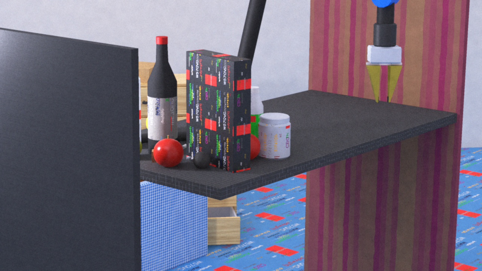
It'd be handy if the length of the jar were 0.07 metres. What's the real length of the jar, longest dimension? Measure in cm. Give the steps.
Depth ≈ 269.6 cm
Edges: (274, 112), (274, 160)
Size in the image = 160 - 112 = 48 px
Focal length ≈ 1070 px
True size = depth · size in the image / focal length = 269.6 · 48 / 1070 = 12.1 cm
